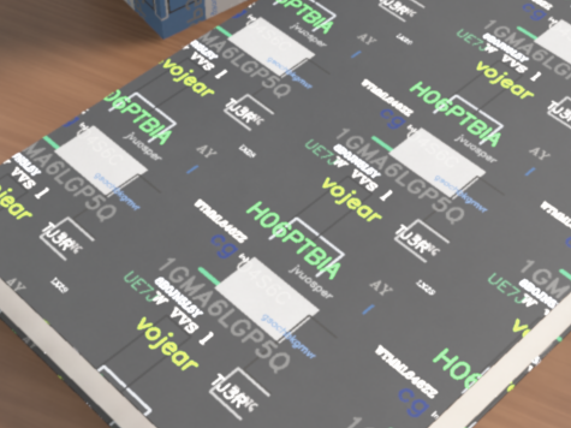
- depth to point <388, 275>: 14 in
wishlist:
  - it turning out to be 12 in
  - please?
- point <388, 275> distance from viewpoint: 14 in
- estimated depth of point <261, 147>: 16 in
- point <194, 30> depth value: 19 in
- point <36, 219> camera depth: 15 in
